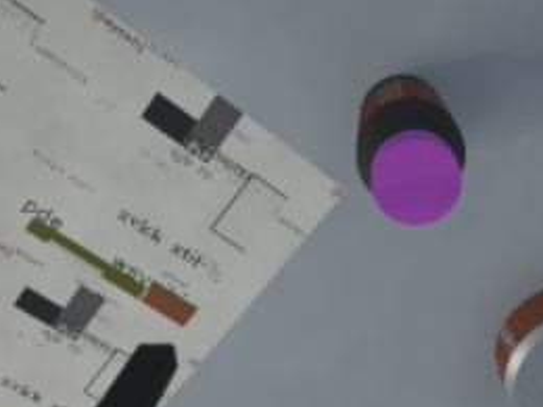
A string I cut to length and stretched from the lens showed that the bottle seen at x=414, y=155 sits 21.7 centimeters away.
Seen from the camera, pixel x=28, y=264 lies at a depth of 41.9 centimeters.
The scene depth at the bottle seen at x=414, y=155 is 21.7 centimeters.
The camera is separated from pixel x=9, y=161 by 39.2 centimeters.
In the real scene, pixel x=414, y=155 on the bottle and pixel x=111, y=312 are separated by 28.2 centimeters, point to point.
